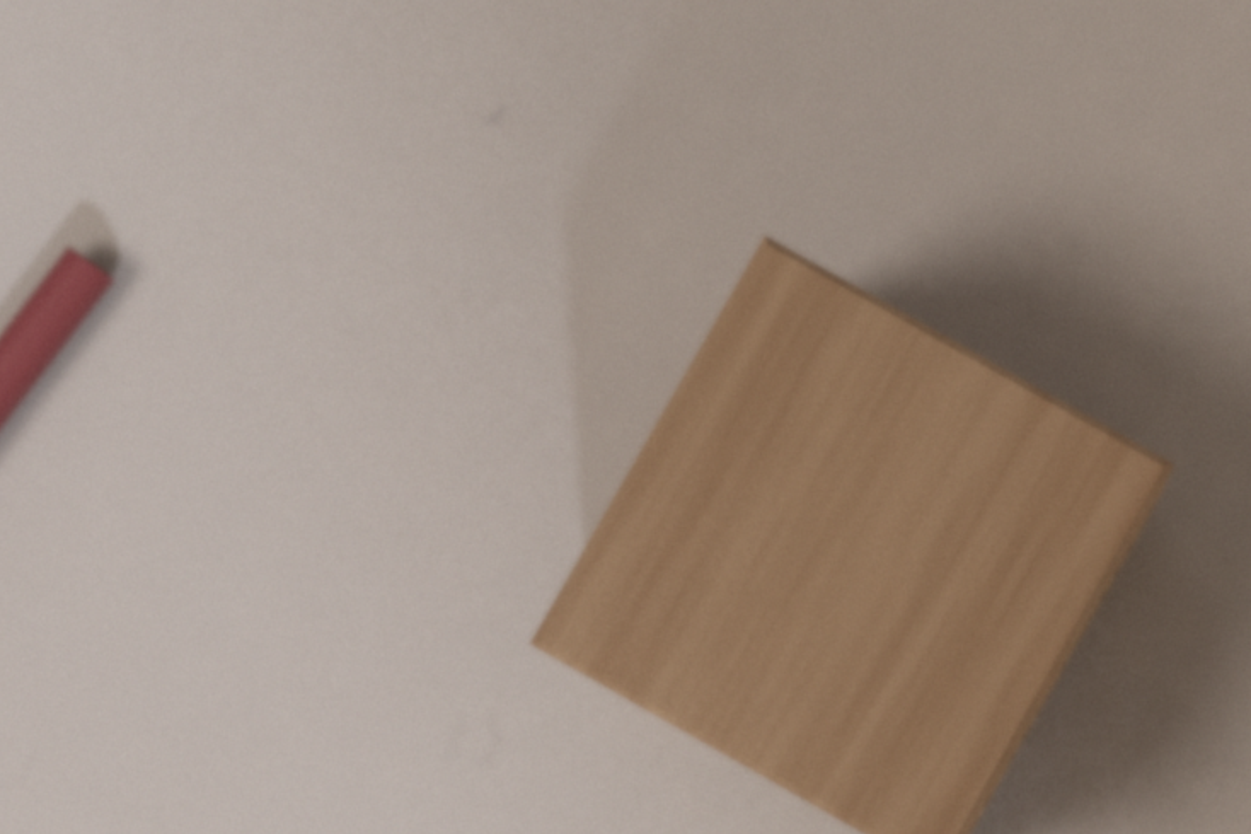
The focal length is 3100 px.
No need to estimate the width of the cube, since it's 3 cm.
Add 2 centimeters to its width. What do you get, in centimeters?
5 centimeters.
